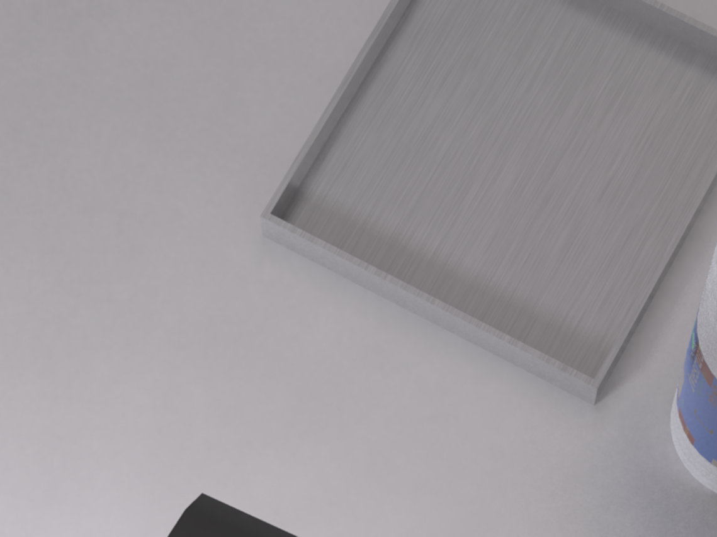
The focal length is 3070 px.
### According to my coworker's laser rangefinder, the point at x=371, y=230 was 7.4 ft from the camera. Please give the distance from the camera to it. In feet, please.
7.4 ft

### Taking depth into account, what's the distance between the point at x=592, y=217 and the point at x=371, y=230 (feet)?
around 0.5 ft

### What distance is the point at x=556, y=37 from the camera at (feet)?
around 7.6 ft

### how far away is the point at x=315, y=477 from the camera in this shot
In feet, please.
around 7.2 ft

